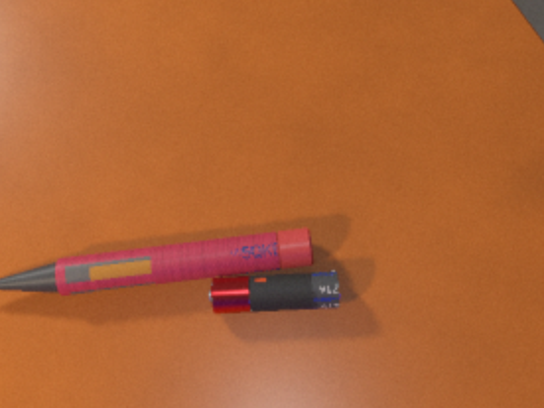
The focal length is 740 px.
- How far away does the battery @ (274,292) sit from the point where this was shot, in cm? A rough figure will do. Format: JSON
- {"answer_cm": 29}
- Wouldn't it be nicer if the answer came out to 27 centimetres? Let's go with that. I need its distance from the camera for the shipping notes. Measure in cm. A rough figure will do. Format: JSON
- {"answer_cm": 29}
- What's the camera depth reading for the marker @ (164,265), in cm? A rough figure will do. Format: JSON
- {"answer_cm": 30}
